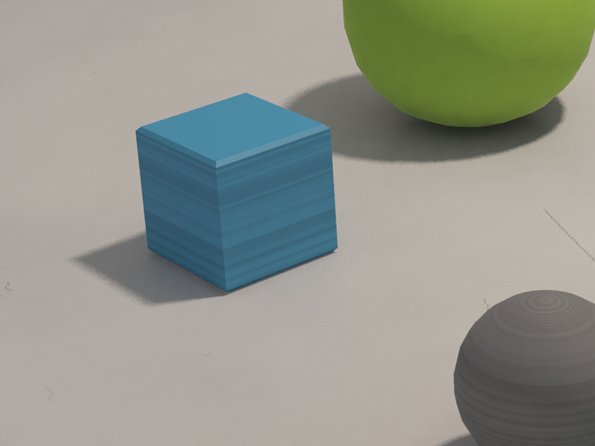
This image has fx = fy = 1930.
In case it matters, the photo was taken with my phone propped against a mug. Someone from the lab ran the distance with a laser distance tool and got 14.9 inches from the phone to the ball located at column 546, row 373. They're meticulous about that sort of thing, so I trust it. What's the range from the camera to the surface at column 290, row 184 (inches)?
19.2 inches
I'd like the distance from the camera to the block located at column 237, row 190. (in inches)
18.8 inches
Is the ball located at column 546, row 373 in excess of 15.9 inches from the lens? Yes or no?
No
